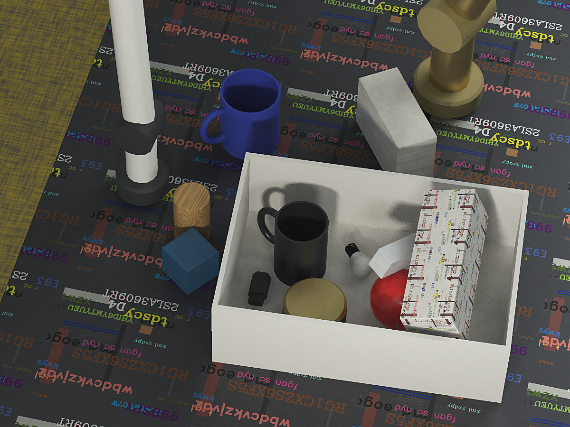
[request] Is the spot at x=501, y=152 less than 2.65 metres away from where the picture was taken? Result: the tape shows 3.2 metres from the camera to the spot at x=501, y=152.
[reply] no
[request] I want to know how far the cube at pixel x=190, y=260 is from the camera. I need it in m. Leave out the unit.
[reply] 3
